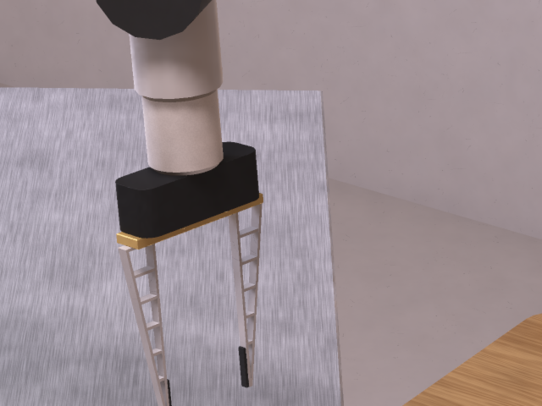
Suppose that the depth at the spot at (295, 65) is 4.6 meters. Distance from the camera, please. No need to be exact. 4.6 meters
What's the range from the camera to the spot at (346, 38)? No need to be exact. approximately 4.5 meters
